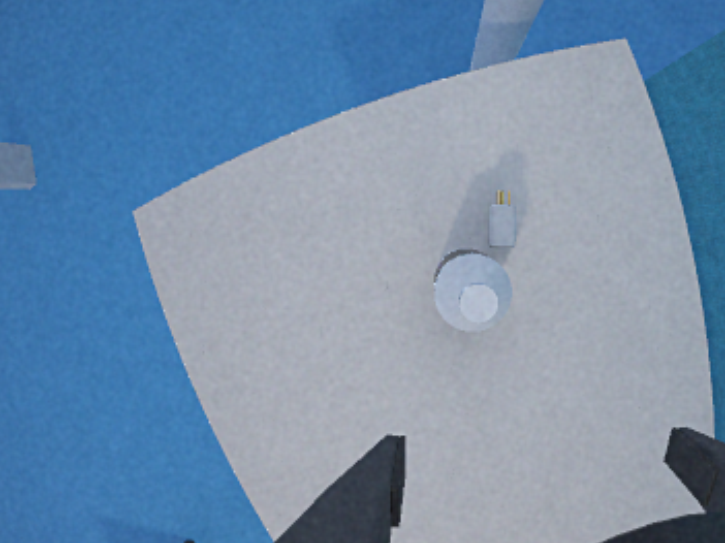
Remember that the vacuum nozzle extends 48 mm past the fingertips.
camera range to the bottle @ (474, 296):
325 mm
